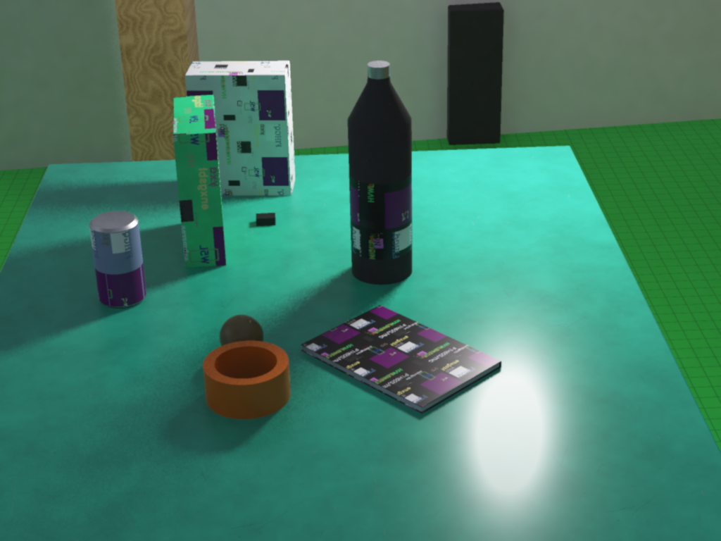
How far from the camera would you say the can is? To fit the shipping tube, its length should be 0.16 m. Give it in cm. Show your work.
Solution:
Physical size ≈ 13.4 cm
Endpoints: (112, 211), (123, 307)
Size in pixels = √((123 - 112)² + (307 - 211)²) = 97 px
Focal length ≈ 1300 px
Depth = focal length × physical size / size in pixels = 1300 × 13.4 / 97 = 179.6 cm
